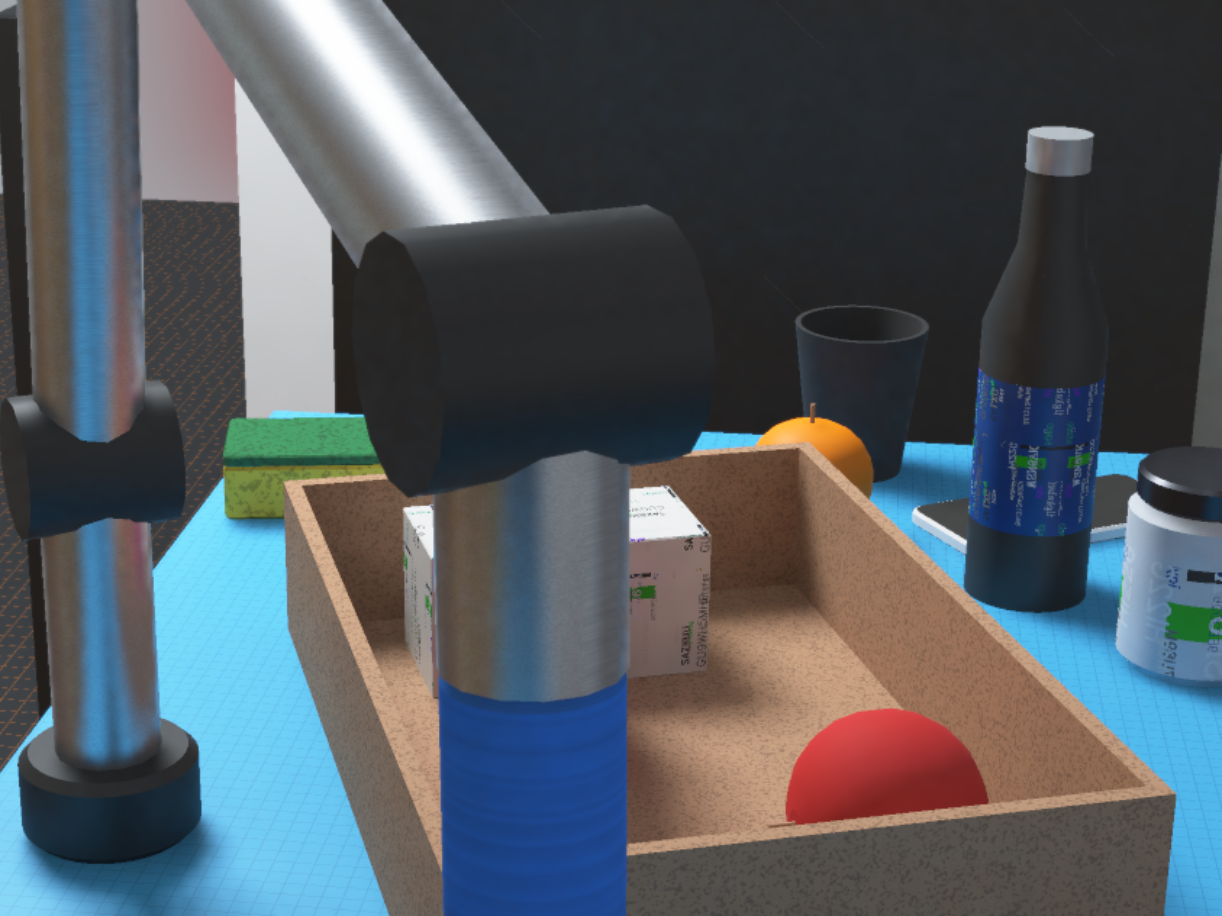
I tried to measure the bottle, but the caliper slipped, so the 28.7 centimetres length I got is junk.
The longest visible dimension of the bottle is 23.5 centimetres.
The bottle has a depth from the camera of 114.1 centimetres.
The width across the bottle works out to 5.9 centimetres.
